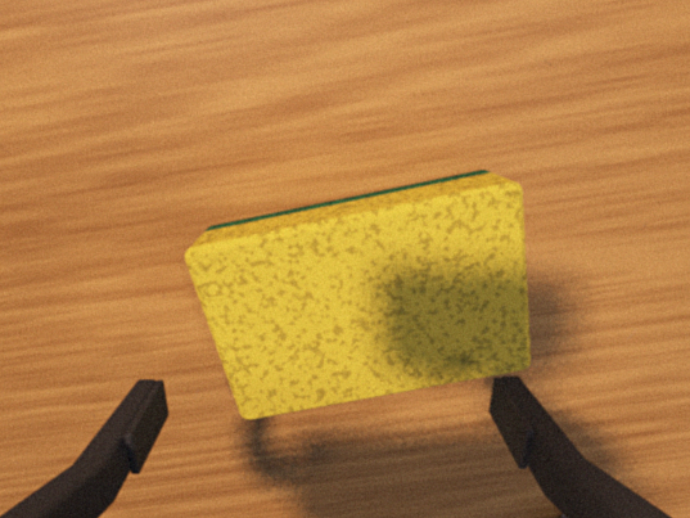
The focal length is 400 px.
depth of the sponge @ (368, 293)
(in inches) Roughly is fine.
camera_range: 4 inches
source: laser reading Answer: 4 inches.
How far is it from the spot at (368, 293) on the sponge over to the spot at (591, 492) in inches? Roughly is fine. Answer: Approx. 2 inches.
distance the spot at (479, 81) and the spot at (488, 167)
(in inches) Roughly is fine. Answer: Approx. 1 inch.
